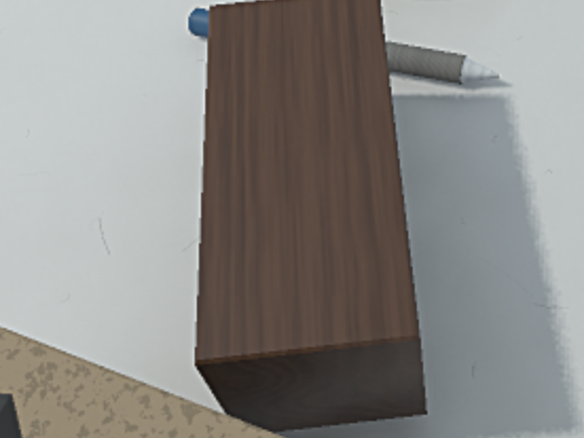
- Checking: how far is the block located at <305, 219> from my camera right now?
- 8.3 inches
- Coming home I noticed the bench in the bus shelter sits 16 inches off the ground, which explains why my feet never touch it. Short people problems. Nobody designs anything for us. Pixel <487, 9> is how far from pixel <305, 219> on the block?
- 5.3 inches
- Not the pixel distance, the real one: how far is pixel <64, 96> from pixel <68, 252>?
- 2.4 inches
